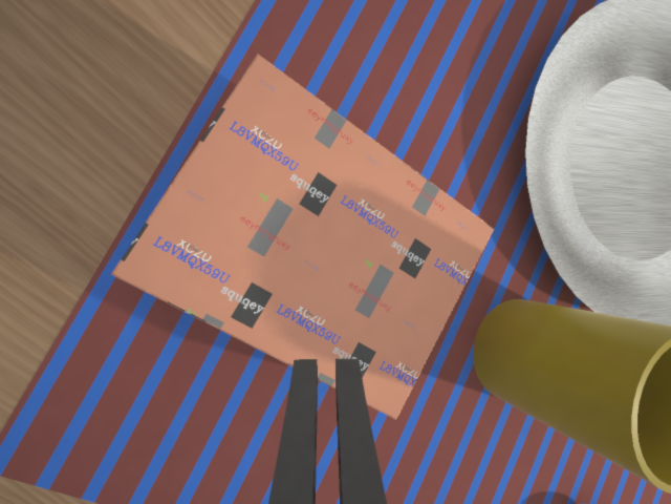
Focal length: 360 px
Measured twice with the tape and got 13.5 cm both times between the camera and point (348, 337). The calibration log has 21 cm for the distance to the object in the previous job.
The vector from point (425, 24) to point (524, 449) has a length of 23.4 cm.
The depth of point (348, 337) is 13.5 cm.
